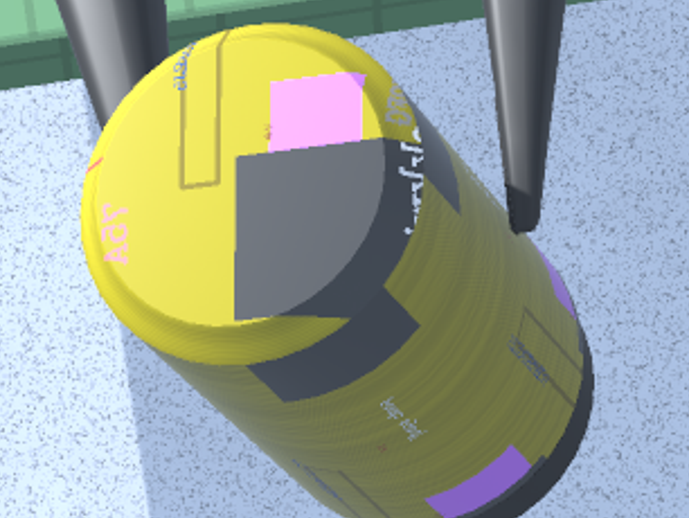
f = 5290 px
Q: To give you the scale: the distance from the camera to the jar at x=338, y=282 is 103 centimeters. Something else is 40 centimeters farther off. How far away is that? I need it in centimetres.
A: 143 centimeters
